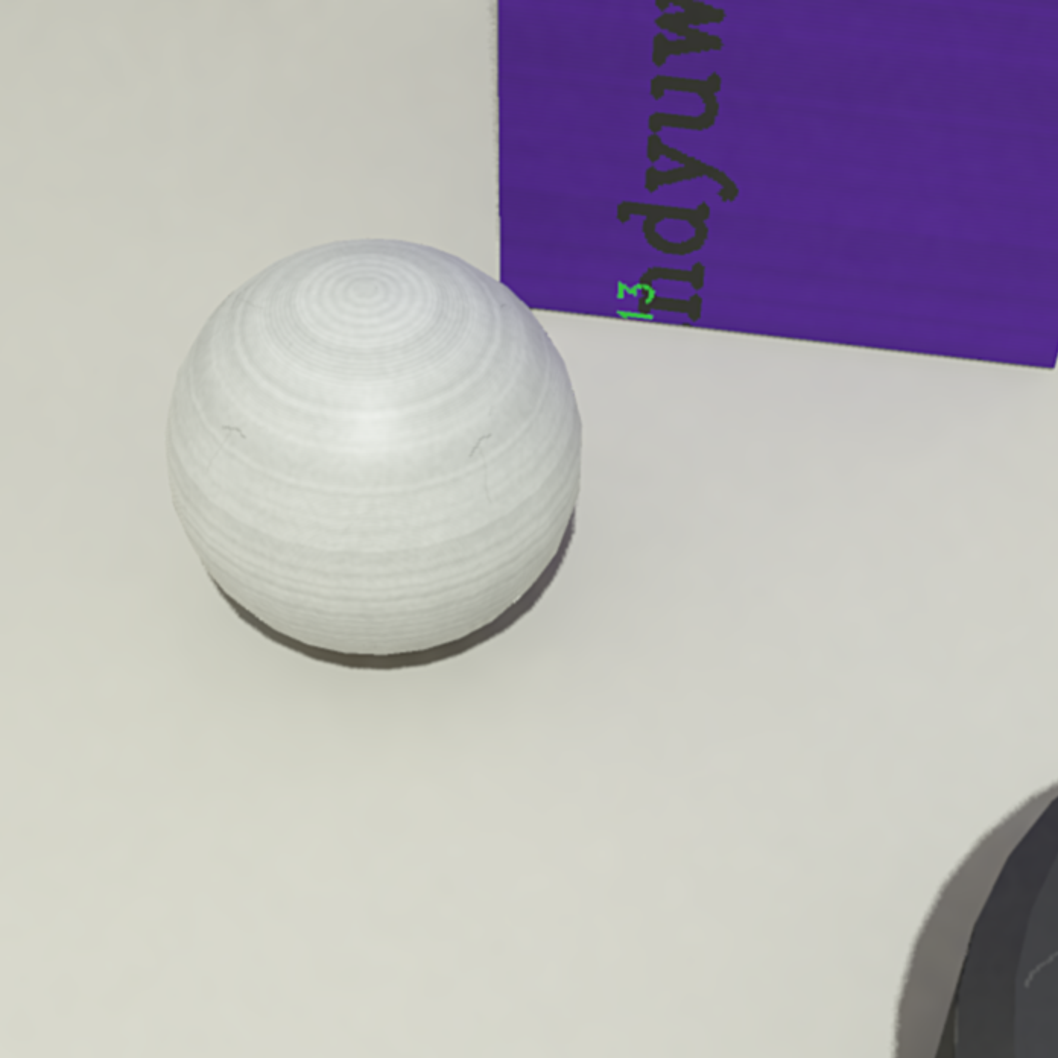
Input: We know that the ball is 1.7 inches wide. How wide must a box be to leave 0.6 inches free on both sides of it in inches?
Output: 2.9
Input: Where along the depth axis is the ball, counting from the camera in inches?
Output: 8.6
